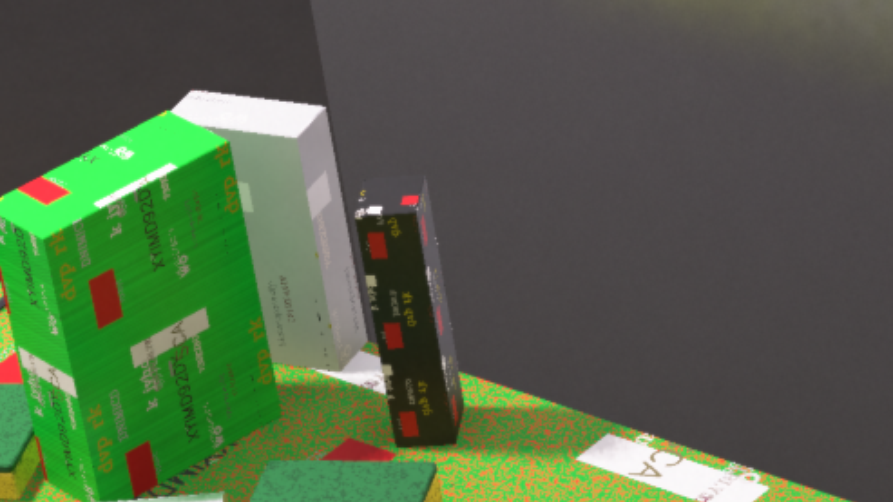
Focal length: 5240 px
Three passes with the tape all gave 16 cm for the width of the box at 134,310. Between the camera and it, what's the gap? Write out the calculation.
Real size: about 16.0 cm (given)
Endpoints: (12, 335), (256, 281)
Size in the image = sqrt((256 - 12)^2 + (335 - 281)^2) = 250 px
Depth = focal length * real size / size in the image = 5240 * 16.0 / 250 = 335.4 cm
